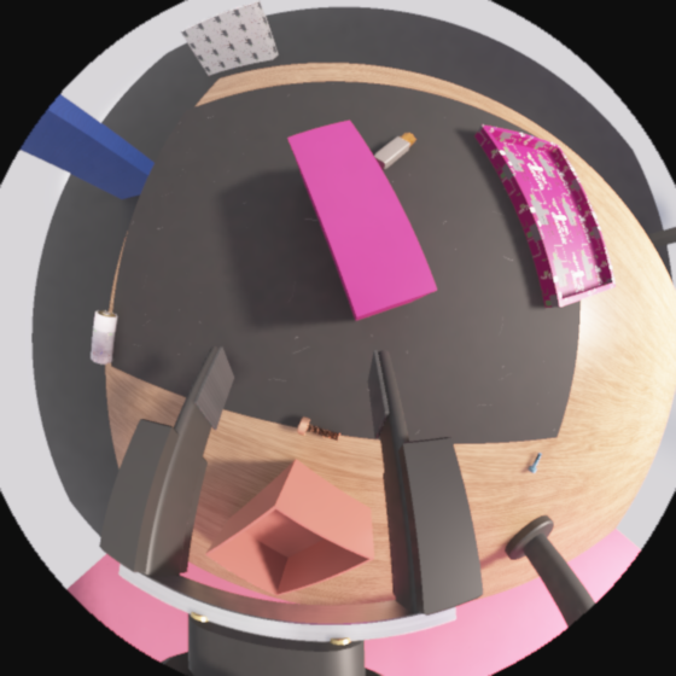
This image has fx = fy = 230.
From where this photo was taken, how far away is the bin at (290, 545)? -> 7.6 in
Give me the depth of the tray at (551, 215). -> 6.1 in
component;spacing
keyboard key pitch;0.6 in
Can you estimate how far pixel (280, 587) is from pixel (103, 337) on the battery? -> 14.1 in
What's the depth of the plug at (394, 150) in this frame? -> 6.2 in
